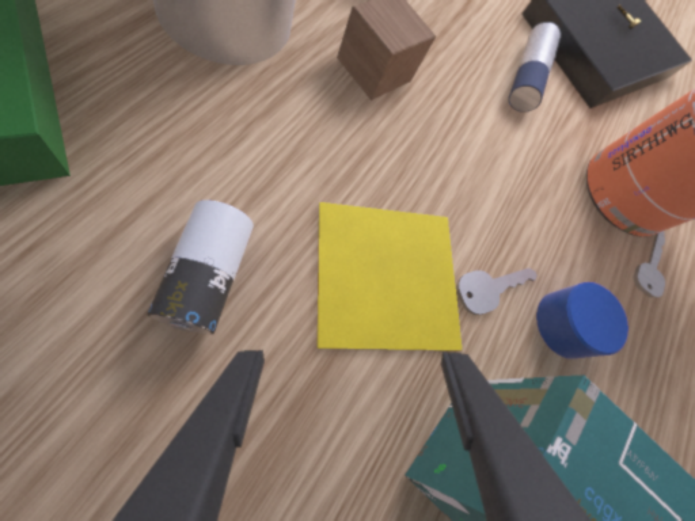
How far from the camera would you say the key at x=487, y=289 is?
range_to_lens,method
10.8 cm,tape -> 10.8 cm
